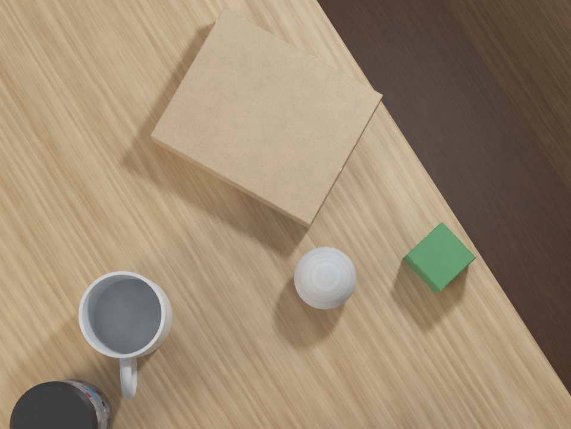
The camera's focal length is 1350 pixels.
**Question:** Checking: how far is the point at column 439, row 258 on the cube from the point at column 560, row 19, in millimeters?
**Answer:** 485 millimetres

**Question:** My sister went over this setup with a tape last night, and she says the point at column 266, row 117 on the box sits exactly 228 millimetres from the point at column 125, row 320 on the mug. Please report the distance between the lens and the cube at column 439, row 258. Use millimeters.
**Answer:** 1208 millimetres

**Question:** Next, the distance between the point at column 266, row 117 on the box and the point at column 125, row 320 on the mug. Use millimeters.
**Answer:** 228 millimetres

